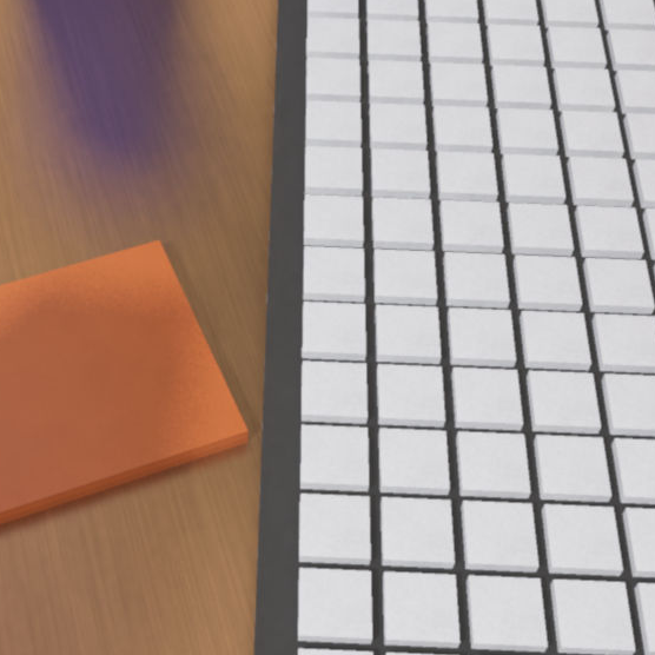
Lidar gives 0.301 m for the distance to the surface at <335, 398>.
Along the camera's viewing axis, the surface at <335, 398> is 0.301 m out.
